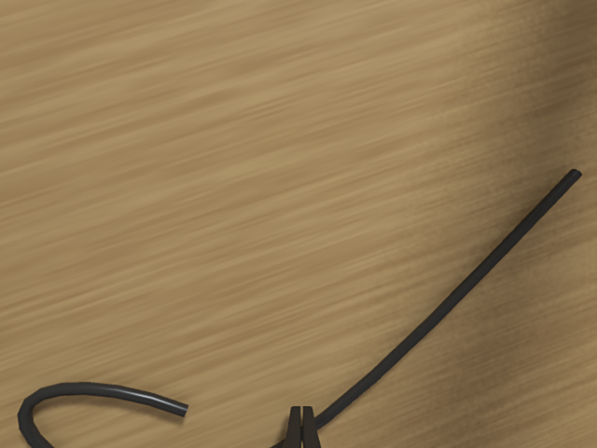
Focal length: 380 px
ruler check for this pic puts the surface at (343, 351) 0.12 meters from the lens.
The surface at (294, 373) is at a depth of 0.119 meters.
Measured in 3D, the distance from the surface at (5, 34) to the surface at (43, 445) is 0.114 meters.
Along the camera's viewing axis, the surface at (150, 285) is 0.111 meters out.
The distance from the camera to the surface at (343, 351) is 0.12 meters.
